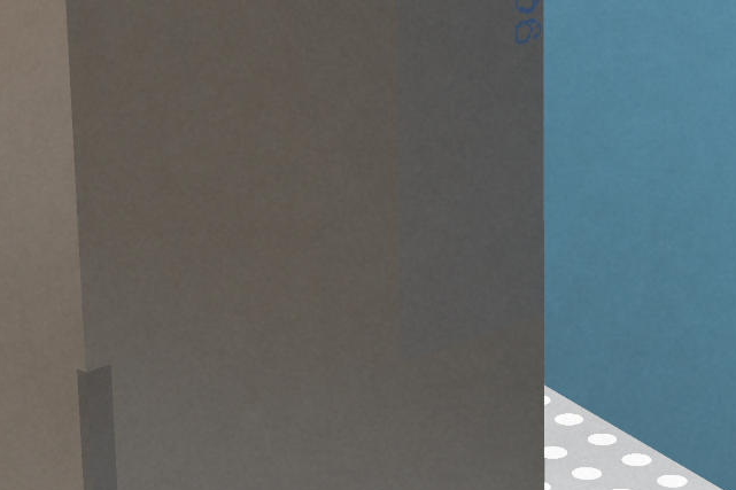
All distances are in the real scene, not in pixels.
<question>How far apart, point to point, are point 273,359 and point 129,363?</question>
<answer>22 millimeters</answer>
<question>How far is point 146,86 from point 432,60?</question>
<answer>43 millimeters</answer>
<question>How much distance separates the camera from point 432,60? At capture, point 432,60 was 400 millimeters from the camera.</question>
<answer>400 millimeters</answer>
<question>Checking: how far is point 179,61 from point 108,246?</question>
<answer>23 millimeters</answer>
